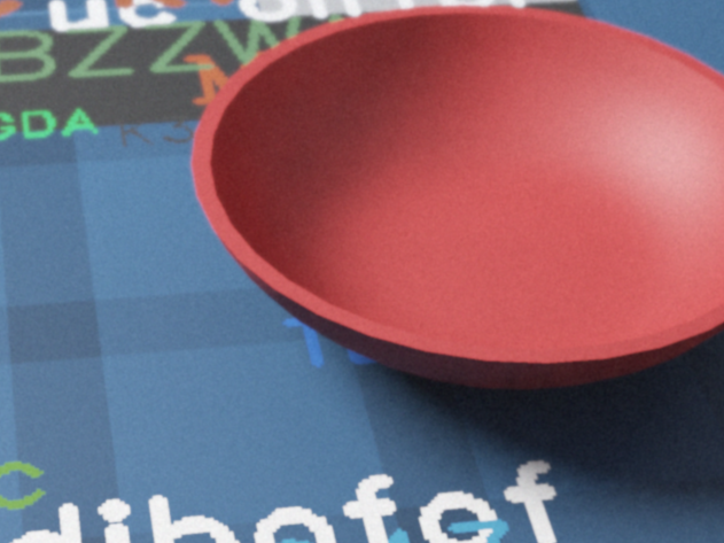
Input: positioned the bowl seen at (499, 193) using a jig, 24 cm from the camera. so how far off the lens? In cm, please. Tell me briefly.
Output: Based on your figure, 24 cm.
